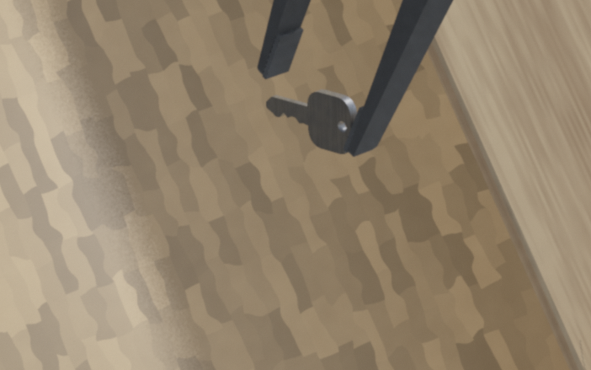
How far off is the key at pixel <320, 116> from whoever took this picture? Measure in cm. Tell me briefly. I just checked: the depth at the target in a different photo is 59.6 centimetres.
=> It's roughly 101.4 centimetres from the lens.
